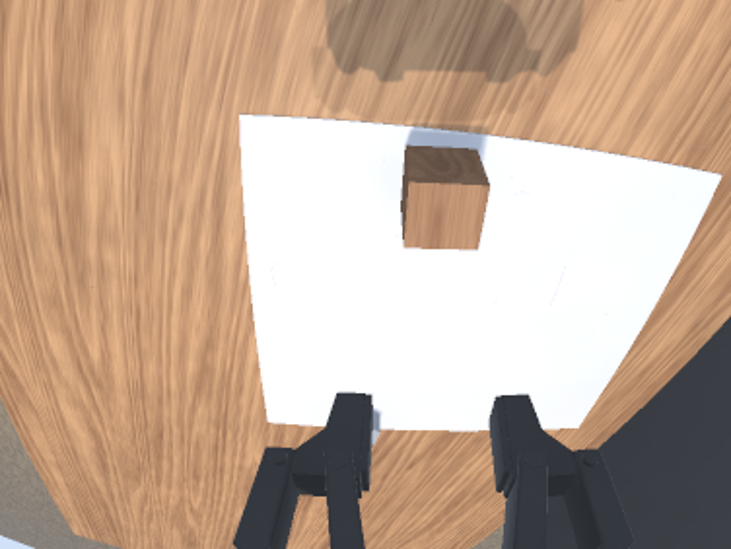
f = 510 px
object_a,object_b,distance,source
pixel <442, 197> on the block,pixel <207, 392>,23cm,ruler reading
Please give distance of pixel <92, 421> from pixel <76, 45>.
31cm
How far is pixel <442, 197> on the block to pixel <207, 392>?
23cm
